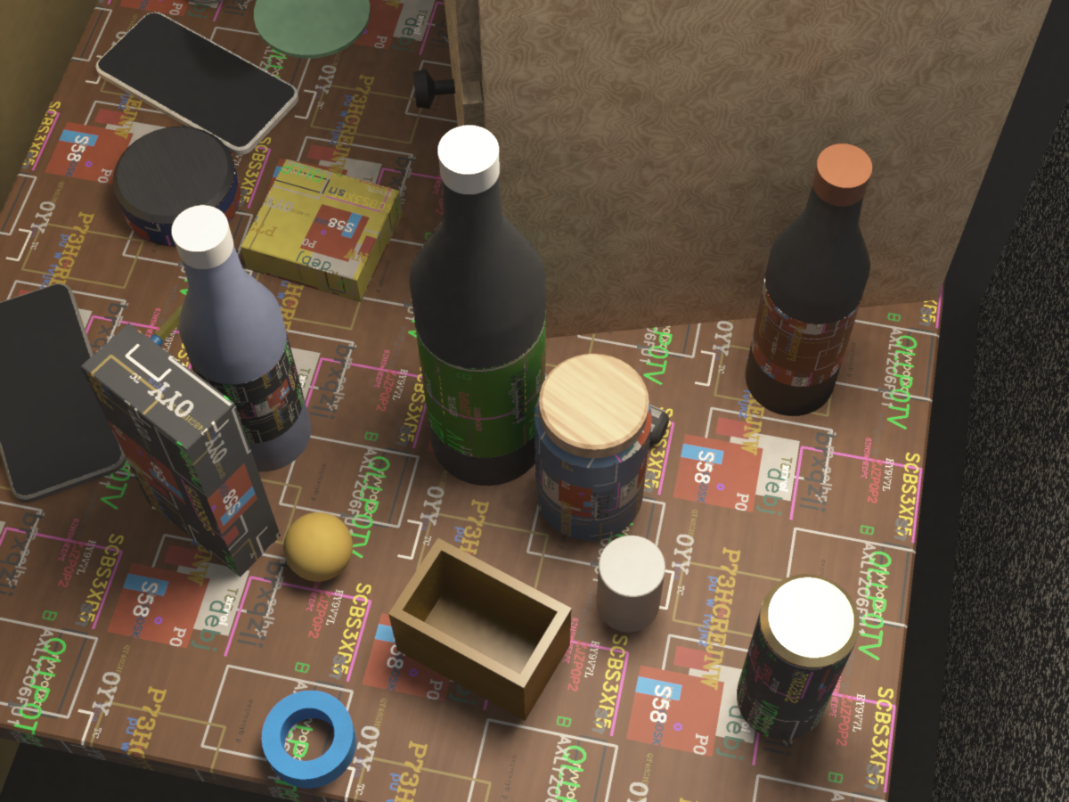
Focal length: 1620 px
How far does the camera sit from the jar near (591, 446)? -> Roughly 92.2 centimetres.
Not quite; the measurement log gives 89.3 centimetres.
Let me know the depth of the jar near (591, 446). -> From what you told me, 89.3 centimetres.
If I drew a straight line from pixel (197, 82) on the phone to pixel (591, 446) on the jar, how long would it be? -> It comes to 46.5 centimetres.
